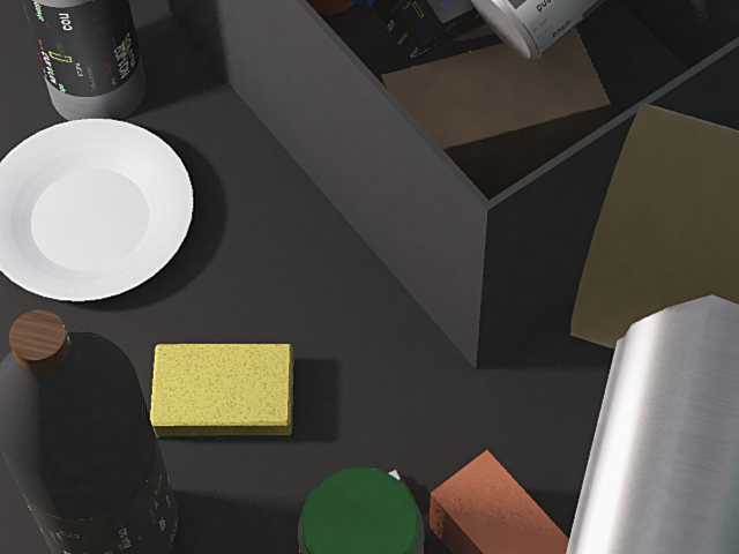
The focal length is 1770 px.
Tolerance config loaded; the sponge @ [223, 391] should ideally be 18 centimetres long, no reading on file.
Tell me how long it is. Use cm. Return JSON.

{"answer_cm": 9.8}

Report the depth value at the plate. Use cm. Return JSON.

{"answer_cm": 133.5}

